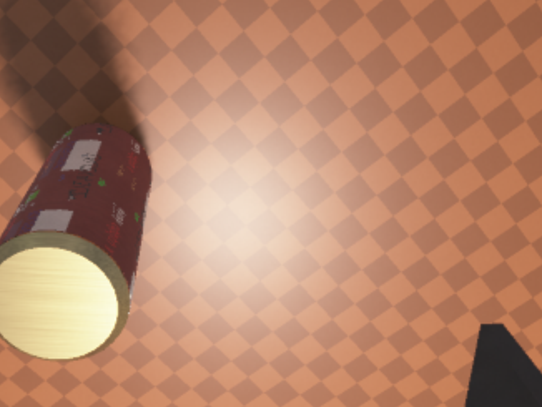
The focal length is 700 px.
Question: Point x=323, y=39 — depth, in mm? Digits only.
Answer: 340

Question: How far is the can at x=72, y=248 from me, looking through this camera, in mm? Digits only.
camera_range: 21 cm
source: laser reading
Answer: 210

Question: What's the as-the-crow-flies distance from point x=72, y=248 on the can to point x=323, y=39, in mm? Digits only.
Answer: 161

